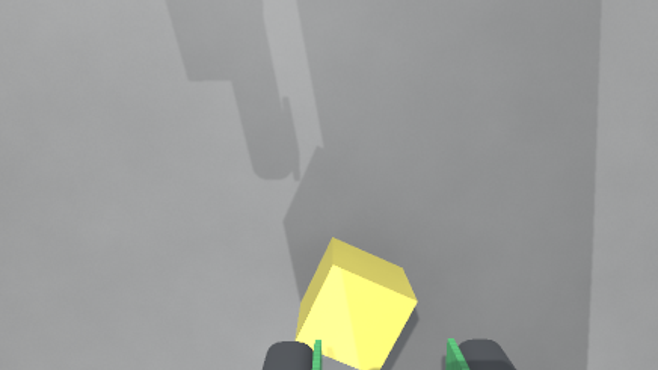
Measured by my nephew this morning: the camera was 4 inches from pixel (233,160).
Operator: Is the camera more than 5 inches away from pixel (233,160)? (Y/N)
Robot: N.
